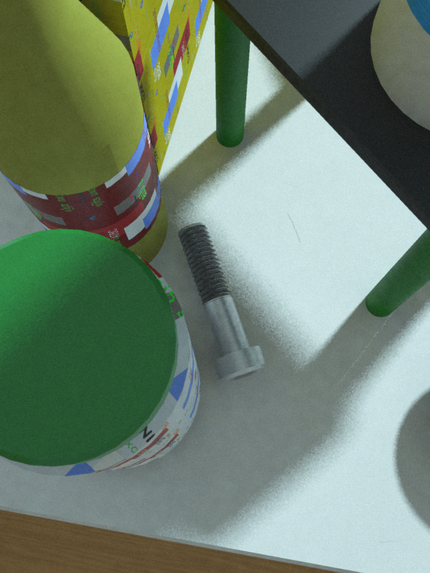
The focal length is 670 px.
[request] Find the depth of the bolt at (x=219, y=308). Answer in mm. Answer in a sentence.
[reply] I'd say 327 mm.
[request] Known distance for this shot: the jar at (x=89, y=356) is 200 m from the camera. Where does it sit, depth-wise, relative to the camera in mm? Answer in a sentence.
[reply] Roughly 196 mm. The 200 m figure must have the wrong number or unit.
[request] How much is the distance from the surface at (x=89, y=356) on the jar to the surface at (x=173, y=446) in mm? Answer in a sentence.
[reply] My estimate is 134 mm.
